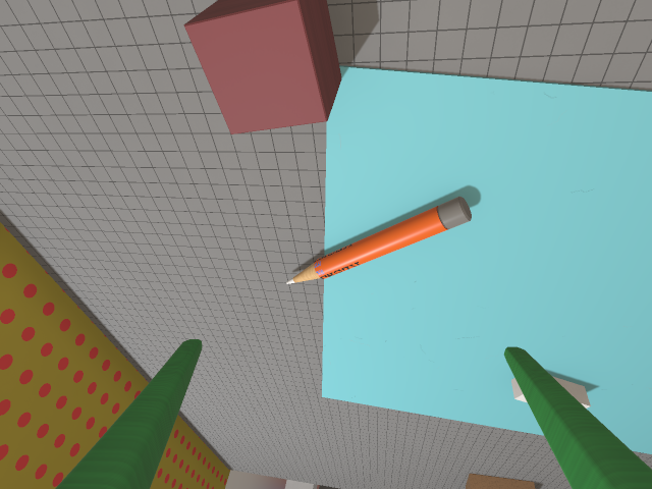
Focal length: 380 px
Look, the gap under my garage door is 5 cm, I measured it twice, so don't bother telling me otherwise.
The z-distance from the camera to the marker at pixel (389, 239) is 22.4 cm.
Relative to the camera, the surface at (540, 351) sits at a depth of 30 cm.
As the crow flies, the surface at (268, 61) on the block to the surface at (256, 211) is 12.3 cm.
